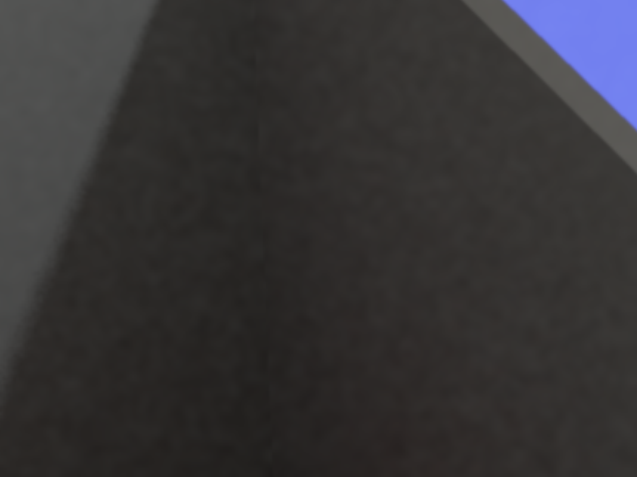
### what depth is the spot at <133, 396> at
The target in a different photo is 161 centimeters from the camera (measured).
The camera is 84 centimeters from the spot at <133, 396>.

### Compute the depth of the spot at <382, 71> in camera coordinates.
It's roughly 73.3 centimeters from the lens.

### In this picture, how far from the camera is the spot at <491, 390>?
About 73 centimeters from the camera.

